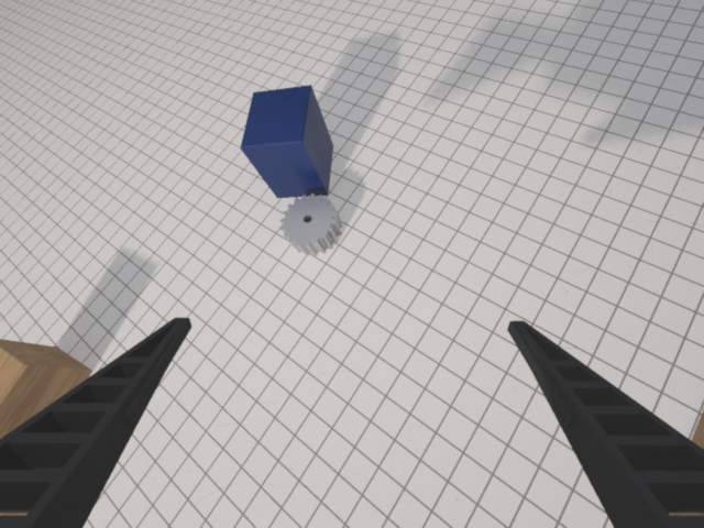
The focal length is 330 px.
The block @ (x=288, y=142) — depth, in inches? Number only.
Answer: 7.4
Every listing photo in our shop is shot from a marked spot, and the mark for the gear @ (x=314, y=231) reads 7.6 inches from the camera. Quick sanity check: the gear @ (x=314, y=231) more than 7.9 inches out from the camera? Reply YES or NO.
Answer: NO
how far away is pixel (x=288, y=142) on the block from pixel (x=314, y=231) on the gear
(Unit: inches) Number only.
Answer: 2
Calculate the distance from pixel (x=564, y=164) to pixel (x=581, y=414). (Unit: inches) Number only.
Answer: 6.5
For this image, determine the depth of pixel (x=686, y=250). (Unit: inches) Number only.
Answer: 6.5
